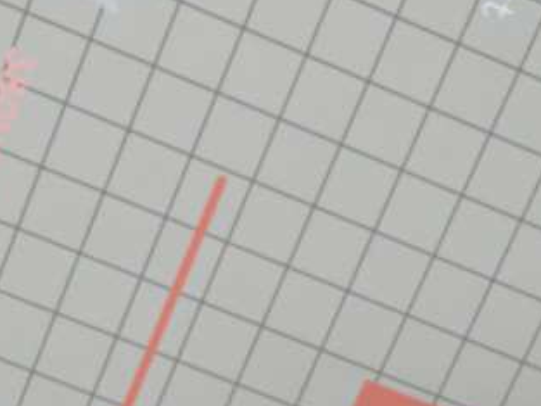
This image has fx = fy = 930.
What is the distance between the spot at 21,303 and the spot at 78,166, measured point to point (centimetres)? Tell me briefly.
Somewhere around 2.2 cm.

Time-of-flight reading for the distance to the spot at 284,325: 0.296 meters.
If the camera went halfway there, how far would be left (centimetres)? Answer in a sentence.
That comes to 14.8 cm.

